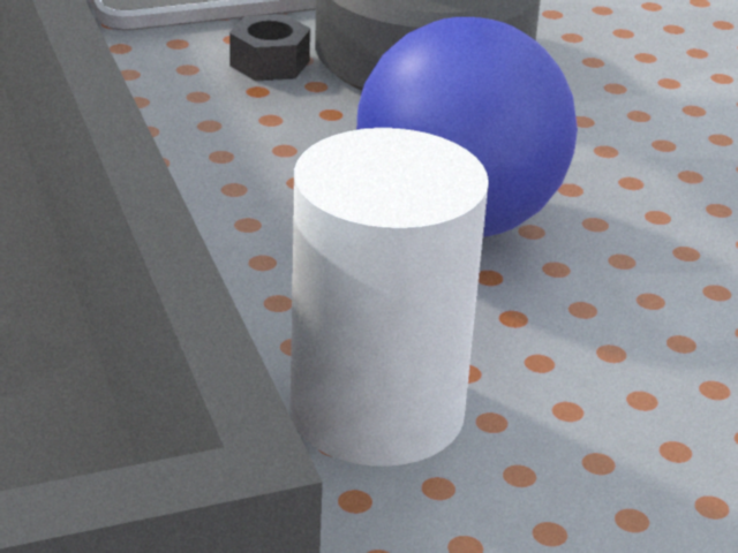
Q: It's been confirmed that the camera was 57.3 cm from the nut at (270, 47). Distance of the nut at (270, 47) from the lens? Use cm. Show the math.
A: Depth ≈ 57.3 cm (as stated)
No estimate is needed, so the answer is 57.3 cm.
